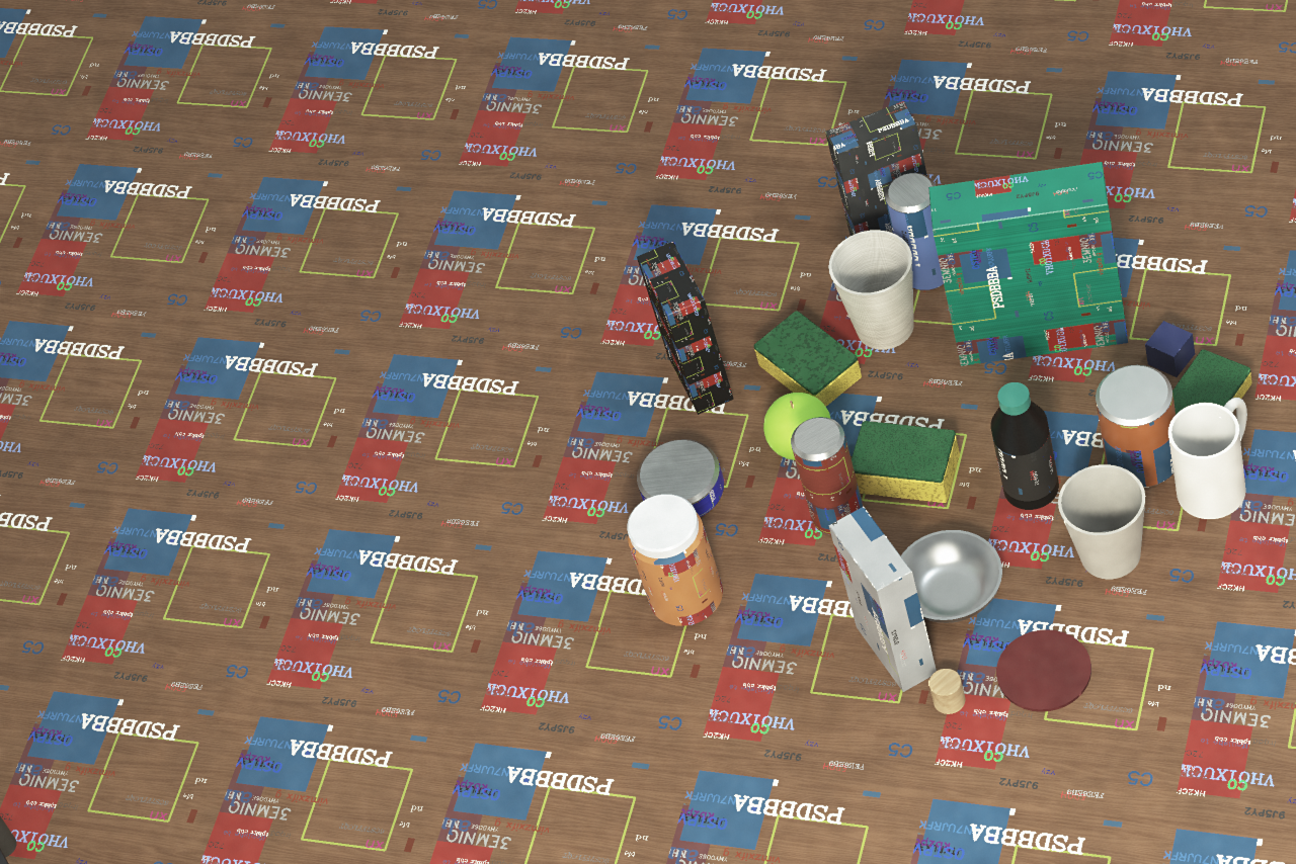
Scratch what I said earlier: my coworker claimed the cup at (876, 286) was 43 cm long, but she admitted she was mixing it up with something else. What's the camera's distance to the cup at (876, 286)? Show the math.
True span ≈ 12.2 cm
Endpoints: (869, 231), (874, 348)
Apparent span = sqrt((874 - 869)^2 + (348 - 231)^2) = 117 px
Focal length ≈ 3540 px
Distance from the camera = focal length * true span / apparent span = 3540 * 12.2 / 117 = 369.1 cm
